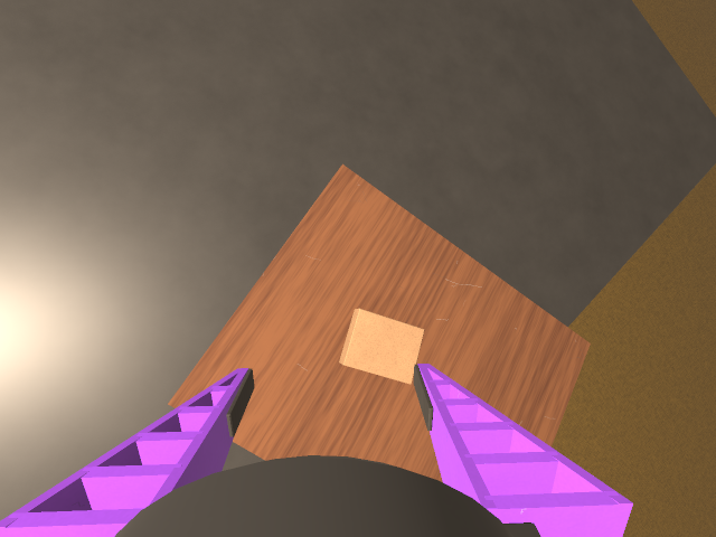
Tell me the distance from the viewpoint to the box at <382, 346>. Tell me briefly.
Estimated at 14.5 in.

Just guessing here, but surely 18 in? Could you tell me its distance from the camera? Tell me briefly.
14.5 in, roughly.

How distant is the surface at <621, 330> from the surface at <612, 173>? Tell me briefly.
Looks like 45.3 in.

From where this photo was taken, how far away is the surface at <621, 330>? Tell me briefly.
That's 53.6 in.

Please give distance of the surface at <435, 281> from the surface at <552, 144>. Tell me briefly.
It comes to 12 in.

